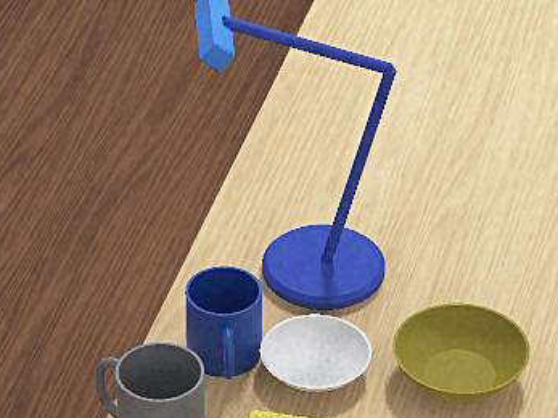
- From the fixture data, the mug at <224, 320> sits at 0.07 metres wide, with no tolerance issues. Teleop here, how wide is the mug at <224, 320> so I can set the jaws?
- 0.07 metres
